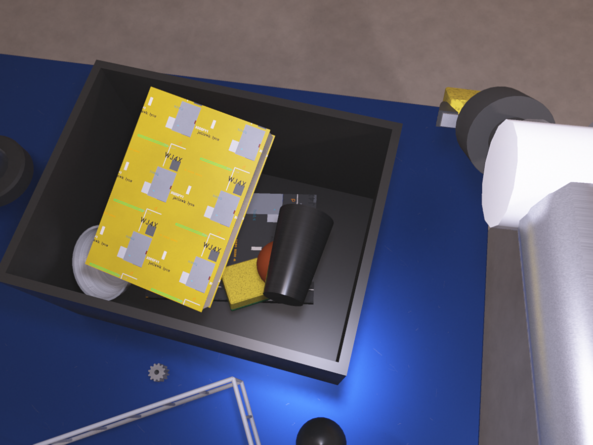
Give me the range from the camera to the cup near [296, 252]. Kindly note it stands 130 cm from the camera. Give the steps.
Distance from the camera ≈ 130.0 cm (as stated)
Answer: 130.0 cm
